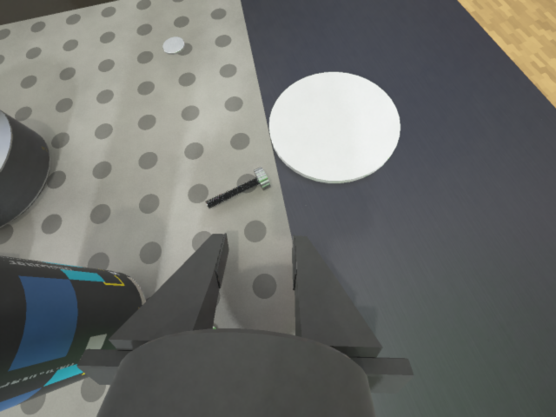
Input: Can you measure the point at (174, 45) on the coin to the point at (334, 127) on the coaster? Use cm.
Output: roughly 15.4 cm
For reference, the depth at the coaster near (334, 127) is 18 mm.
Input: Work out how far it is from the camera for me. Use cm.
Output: I think there's been a mix-up: it looks like 17.6 cm, not 18 mm.
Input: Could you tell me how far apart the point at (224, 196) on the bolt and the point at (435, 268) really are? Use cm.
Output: roughly 13 cm
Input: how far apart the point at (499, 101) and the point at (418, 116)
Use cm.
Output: roughly 5.7 cm
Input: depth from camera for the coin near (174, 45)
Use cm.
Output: roughly 21.5 cm
